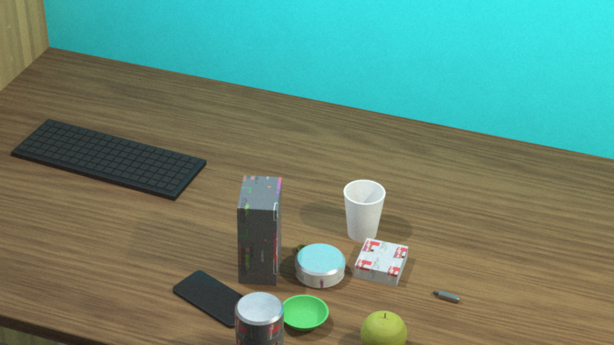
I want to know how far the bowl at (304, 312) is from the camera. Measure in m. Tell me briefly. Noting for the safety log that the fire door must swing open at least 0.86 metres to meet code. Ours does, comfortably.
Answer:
About 1.85 metres.
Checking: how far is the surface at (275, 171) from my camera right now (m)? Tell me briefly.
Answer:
That's 2.18 metres.
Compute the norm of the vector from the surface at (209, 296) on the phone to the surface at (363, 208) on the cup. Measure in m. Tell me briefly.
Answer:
About 0.31 metres, straight-line.
